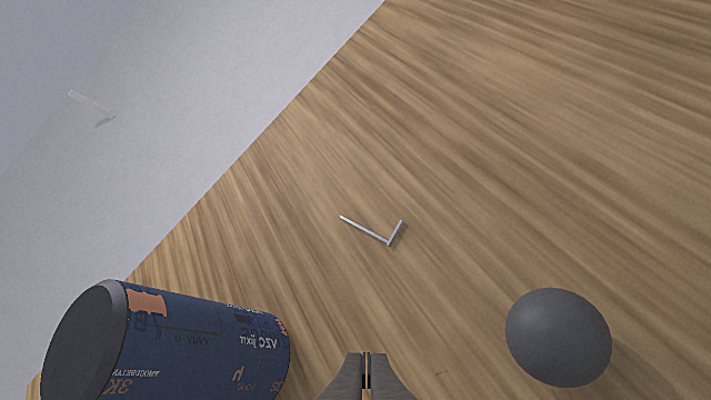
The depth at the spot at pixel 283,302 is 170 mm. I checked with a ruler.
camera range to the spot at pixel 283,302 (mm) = 170
